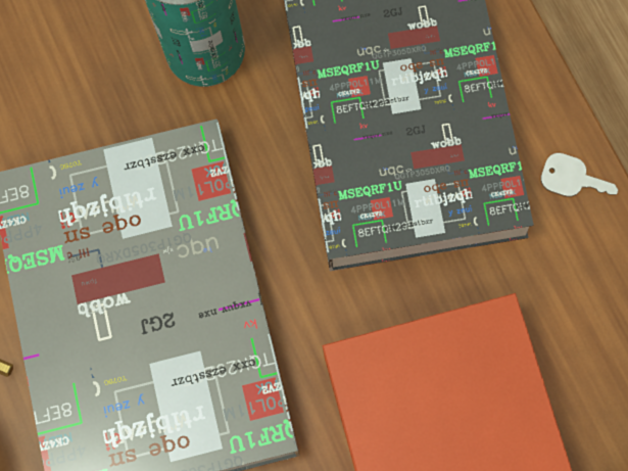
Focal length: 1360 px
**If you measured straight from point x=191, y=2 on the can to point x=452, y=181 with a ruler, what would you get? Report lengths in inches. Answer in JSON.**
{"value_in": 7.8}

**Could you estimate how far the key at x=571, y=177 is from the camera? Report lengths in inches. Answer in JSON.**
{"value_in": 34.4}

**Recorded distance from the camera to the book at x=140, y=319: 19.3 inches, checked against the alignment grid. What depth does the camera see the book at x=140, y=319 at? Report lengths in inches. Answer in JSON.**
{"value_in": 19.3}

